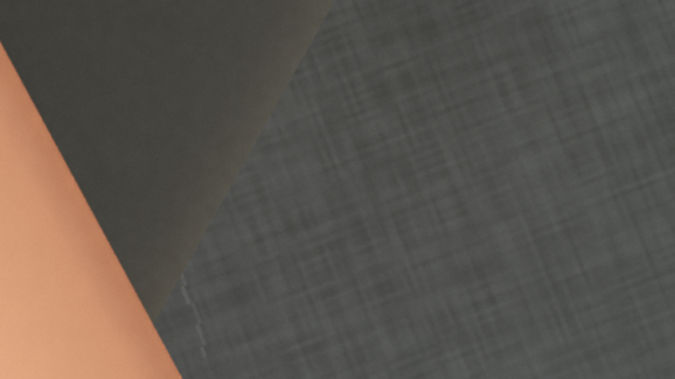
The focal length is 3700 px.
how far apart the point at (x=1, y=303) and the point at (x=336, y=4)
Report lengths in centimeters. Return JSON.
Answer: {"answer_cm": 38.4}
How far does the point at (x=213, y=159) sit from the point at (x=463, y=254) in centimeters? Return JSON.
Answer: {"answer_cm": 31.9}
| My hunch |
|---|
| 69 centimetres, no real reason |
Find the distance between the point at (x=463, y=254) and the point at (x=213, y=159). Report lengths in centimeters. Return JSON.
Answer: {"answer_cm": 31.9}
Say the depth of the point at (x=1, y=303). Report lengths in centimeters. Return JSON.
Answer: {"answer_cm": 24.2}
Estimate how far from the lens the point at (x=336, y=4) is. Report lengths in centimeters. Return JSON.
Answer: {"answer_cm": 62.4}
